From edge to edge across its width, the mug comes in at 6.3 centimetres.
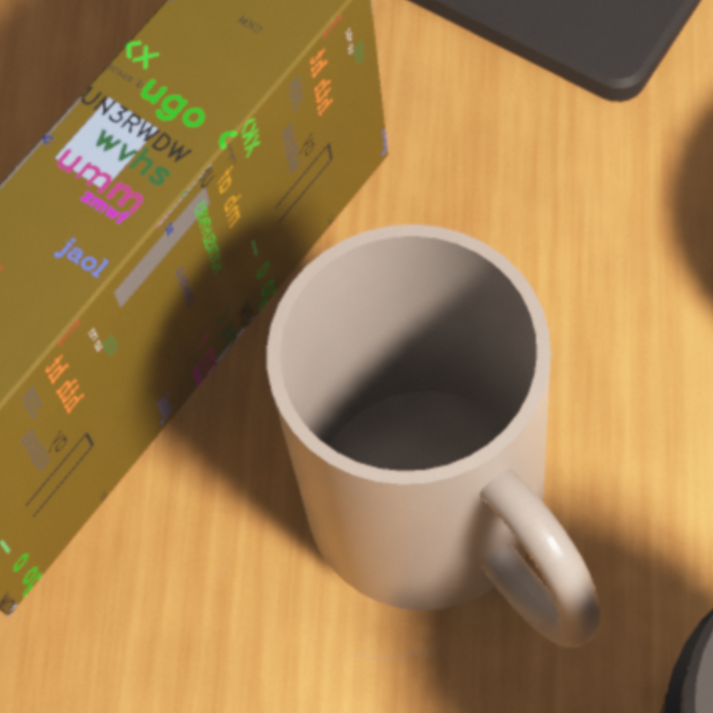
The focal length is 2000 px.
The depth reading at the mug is 57.1 centimetres.
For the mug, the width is 6.3 centimetres.
